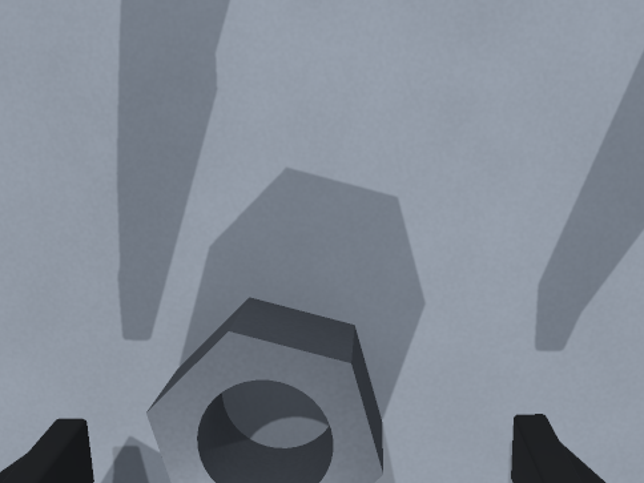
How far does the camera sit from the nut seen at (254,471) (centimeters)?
around 11.3 cm
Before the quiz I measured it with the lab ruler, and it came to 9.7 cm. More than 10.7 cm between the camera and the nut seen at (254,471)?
no
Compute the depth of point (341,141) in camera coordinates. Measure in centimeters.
around 9.3 cm
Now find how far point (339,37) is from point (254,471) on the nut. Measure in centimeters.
around 6.2 cm
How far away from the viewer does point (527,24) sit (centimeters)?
around 8.8 cm
